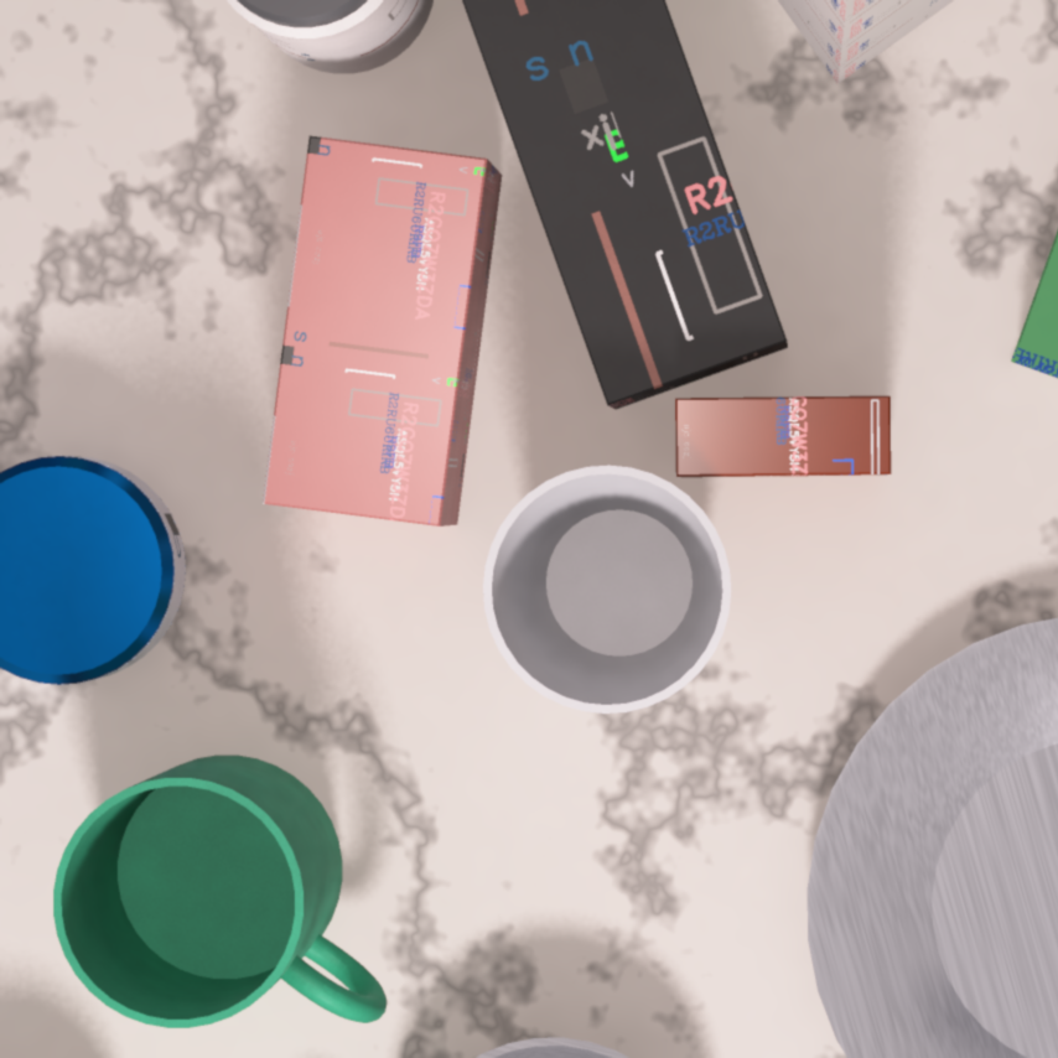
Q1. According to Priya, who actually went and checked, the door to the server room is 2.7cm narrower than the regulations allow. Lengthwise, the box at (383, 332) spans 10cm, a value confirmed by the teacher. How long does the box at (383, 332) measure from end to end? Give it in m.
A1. 0.1 metres.

